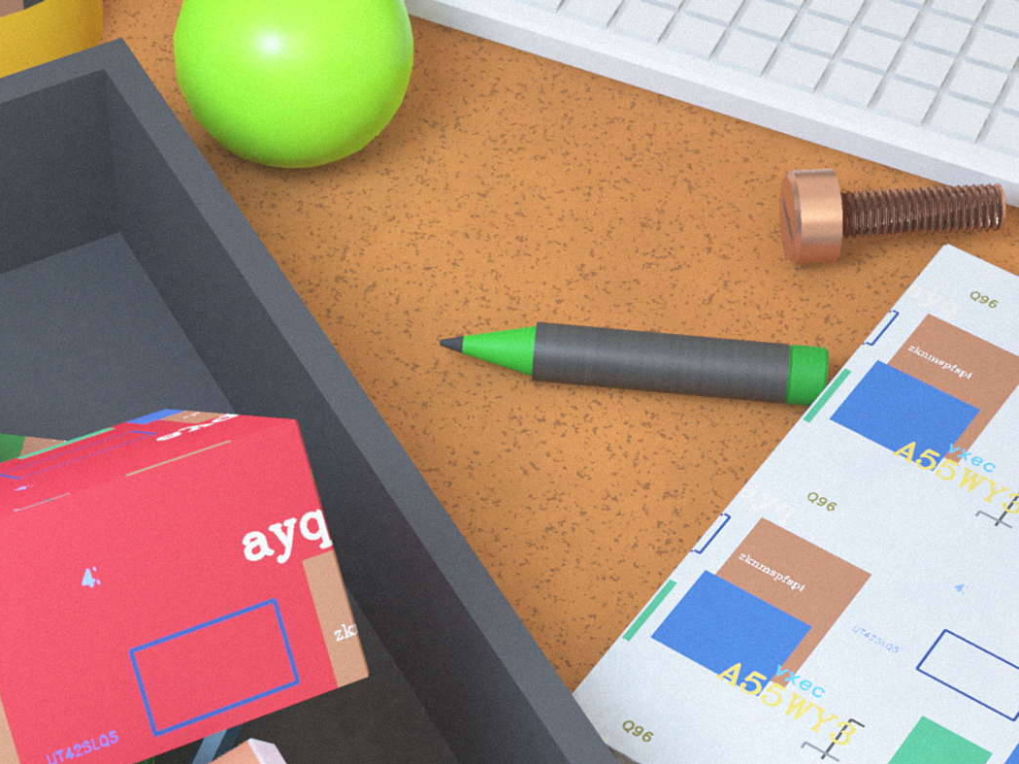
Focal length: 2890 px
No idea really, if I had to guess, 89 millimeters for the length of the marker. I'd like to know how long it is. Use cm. 12.1cm
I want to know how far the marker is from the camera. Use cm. 89.5cm
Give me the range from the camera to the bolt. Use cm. 93.4cm
